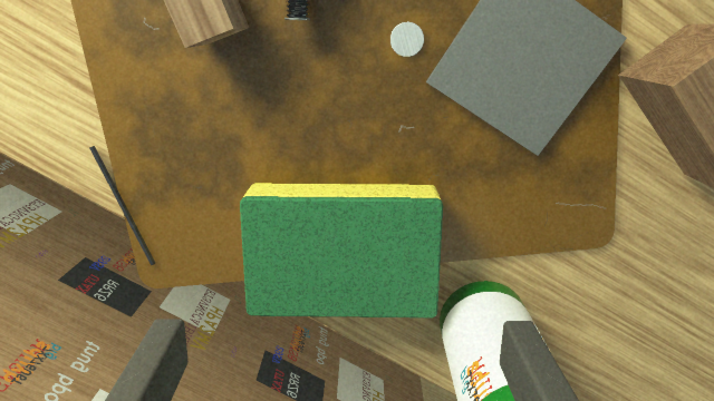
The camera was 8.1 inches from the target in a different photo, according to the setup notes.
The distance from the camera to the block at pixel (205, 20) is 11 inches.
